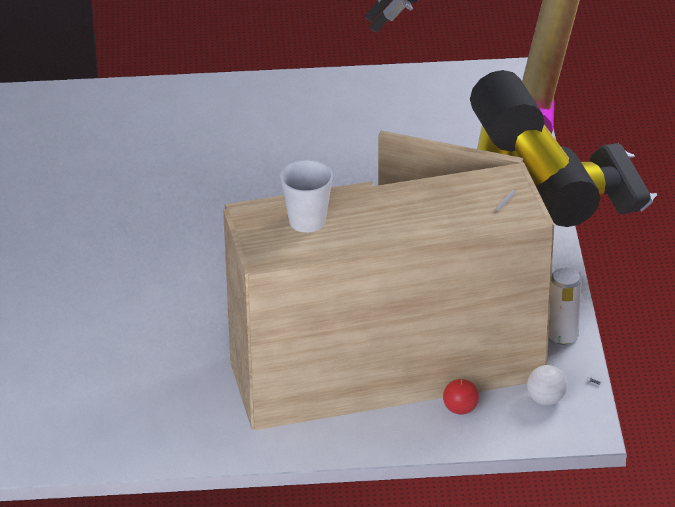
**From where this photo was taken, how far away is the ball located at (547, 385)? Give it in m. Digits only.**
4.39

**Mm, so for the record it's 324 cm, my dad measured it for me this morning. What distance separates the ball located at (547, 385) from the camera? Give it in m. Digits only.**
3.24

